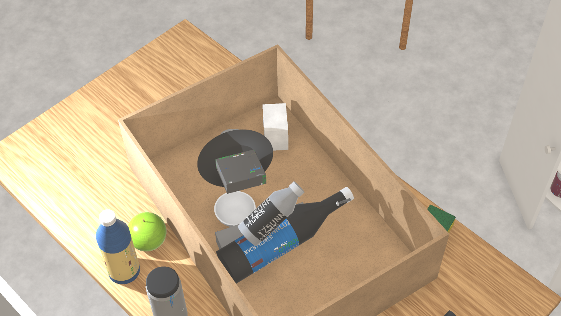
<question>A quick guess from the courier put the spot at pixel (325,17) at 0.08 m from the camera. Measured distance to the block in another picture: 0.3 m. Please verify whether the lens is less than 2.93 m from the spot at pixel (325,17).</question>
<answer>nope</answer>
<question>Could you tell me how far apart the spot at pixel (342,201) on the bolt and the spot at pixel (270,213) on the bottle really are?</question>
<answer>approx. 0.19 m</answer>
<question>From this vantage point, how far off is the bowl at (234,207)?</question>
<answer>approx. 1.84 m</answer>
